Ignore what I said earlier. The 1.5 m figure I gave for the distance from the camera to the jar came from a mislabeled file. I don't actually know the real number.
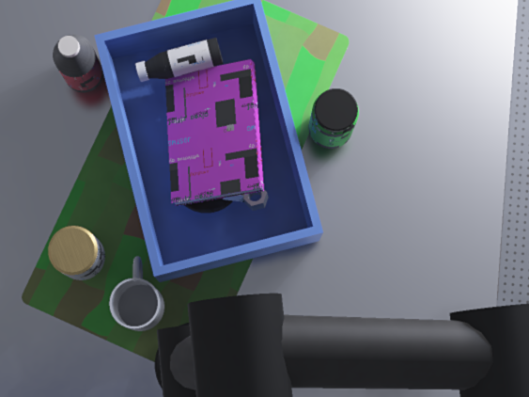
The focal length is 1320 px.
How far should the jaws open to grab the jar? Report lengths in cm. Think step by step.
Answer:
Depth ≈ 196.6 cm
Edges: (312, 111), (355, 125)
Size in pixels = √((355 - 312)² + (125 - 111)²) = 45 px
Physical size = depth · size in pixels / focal length = 196.6 · 45 / 1320 = 6.7 cm
